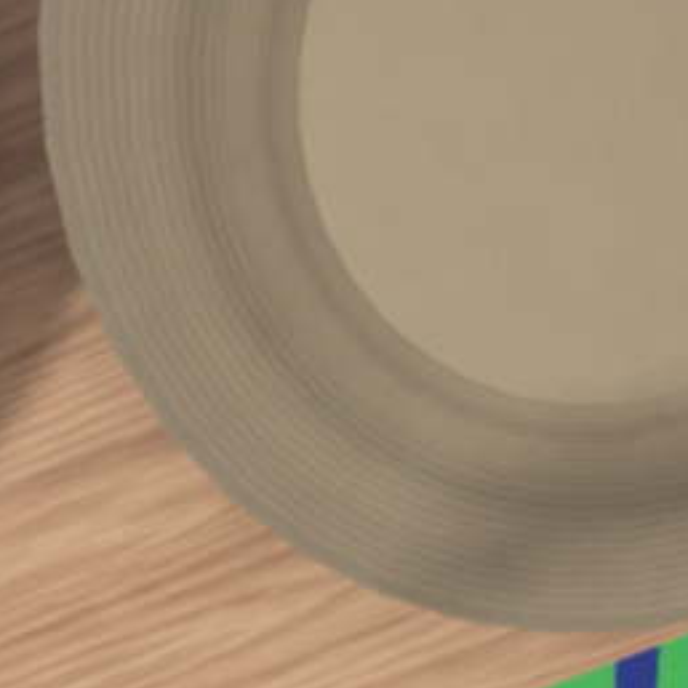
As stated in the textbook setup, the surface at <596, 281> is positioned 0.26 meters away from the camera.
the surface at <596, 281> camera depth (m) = 0.26
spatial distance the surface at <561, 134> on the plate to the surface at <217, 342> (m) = 0.09
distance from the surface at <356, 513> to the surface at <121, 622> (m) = 0.07
